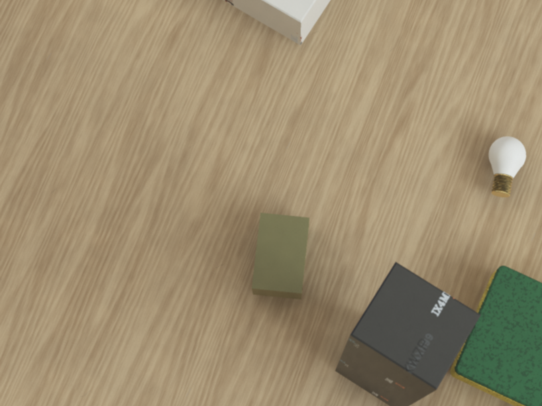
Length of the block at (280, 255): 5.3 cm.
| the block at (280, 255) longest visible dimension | 5.3 cm. |
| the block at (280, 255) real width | 3.2 cm. |
